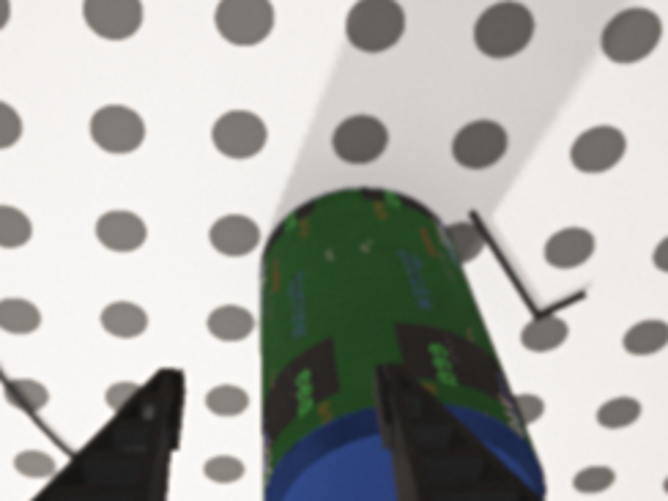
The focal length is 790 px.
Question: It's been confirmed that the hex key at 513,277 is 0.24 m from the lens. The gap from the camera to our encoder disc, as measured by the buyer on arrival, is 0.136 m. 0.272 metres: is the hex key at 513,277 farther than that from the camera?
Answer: Nope.

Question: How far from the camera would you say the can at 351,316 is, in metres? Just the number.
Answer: 0.174

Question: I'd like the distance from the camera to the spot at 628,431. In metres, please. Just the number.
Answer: 0.285

